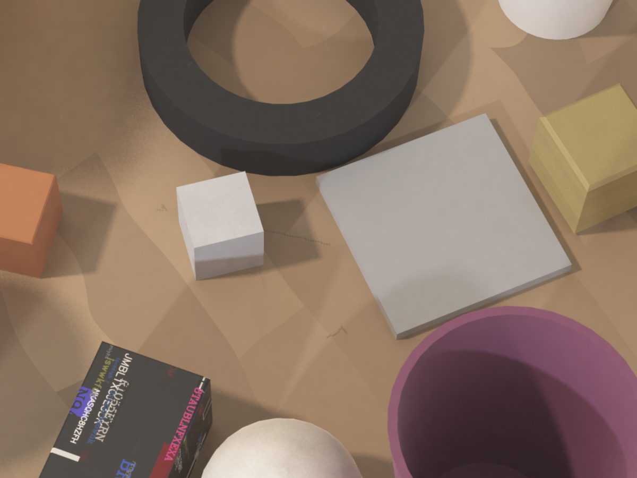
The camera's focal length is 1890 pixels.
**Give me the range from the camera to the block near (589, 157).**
Roughly 69.4 cm

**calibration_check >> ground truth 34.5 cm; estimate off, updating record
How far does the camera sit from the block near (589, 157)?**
34.5 cm

